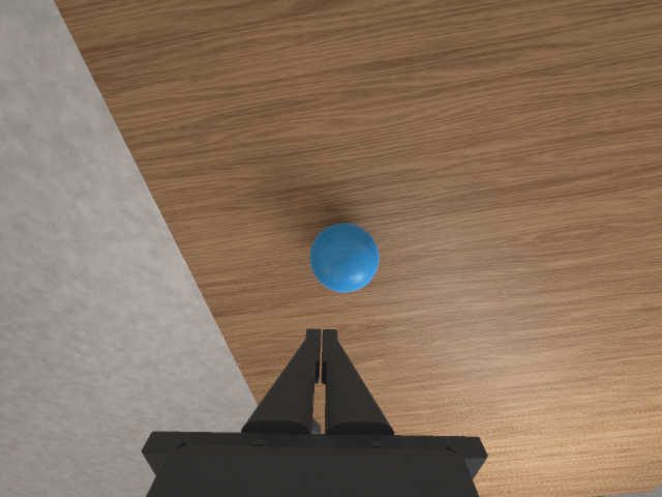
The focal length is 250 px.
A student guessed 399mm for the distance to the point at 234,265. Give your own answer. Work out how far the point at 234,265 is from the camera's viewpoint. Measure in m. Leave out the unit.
0.287

